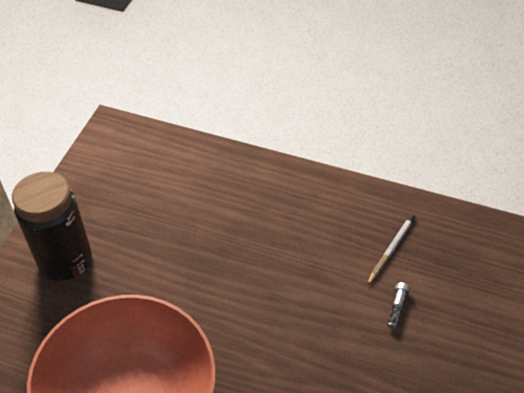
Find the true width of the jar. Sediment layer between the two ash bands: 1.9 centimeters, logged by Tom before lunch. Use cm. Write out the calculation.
Depth ≈ 71.3 cm
Opposite edges: (25, 237), (79, 214)
Size in the image = √((79 - 25)² + (237 - 214)²) = 59 px
Focal length ≈ 700 px
Real size = depth × size in the image / focal length = 71.3 × 59 / 700 = 6.0 cm
